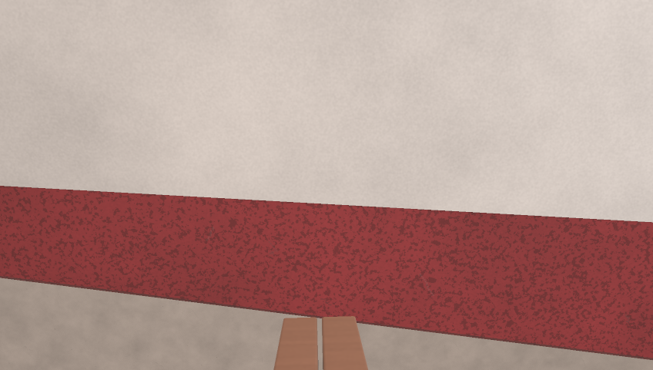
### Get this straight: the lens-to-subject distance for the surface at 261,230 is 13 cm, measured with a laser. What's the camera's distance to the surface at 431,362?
94.6 cm

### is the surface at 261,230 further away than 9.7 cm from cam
Yes

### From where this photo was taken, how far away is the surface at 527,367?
94.8 cm

